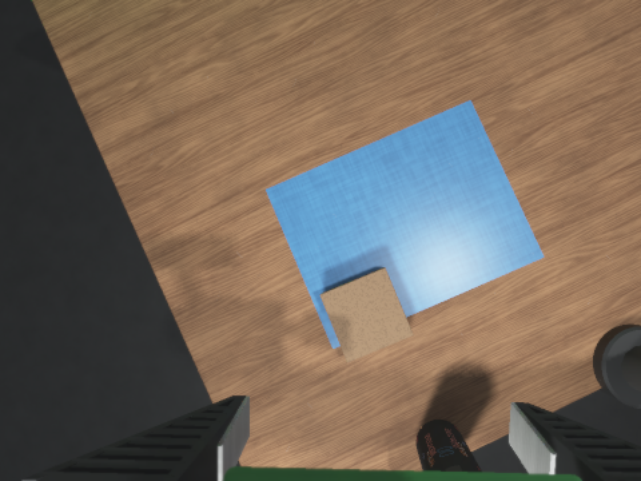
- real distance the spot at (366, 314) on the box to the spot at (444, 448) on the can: 14.8 centimeters
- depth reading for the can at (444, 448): 38.1 centimeters
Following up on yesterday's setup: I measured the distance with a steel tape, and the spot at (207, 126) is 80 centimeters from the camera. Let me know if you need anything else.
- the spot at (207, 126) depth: 80 centimeters
